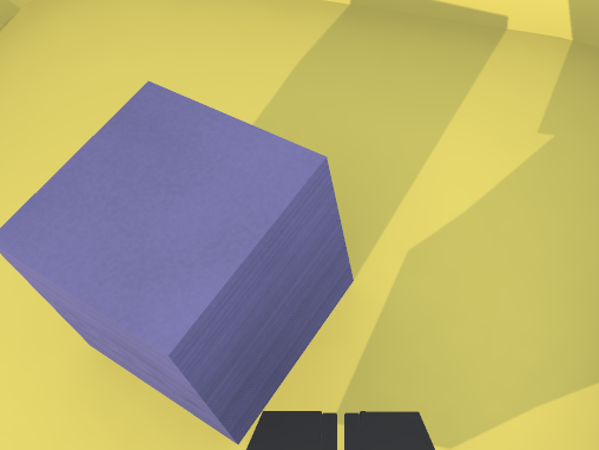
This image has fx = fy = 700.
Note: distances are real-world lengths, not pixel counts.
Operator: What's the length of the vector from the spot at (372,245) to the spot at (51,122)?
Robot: roughly 9.2cm
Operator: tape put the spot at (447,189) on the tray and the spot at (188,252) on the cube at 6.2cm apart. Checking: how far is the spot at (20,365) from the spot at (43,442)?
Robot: roughly 1.7cm
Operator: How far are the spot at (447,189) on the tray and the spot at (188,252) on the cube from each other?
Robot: 6.2cm
